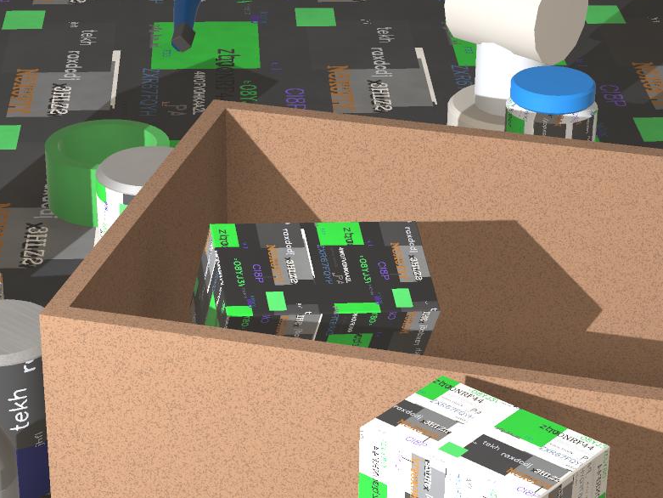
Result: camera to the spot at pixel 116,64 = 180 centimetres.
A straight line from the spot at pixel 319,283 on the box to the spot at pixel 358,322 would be 3.1 centimetres long.
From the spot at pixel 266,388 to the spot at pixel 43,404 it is 17.9 centimetres.
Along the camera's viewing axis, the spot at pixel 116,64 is 180 centimetres out.
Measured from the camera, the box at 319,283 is 112.2 centimetres away.
